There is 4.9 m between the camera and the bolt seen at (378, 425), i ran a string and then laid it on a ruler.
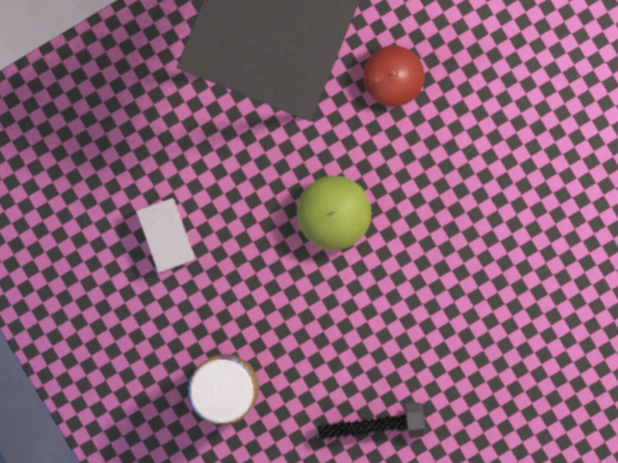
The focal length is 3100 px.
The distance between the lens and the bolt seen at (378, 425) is 4.9 m.
